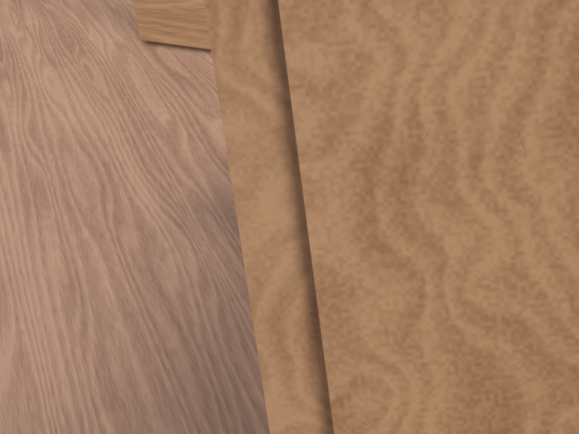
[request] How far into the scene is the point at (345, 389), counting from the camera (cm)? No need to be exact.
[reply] ~25 cm
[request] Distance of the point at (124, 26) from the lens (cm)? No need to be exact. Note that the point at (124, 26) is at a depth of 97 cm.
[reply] 97 cm
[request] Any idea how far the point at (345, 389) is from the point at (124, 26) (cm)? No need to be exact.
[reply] ~76 cm
